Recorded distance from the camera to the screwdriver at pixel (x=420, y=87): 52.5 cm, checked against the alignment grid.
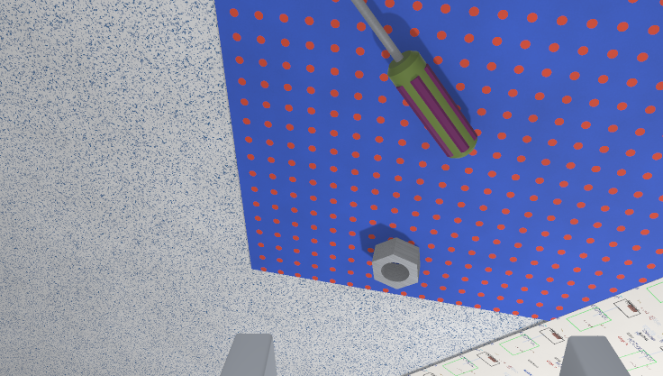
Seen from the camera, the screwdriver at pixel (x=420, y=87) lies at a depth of 52.5 cm.
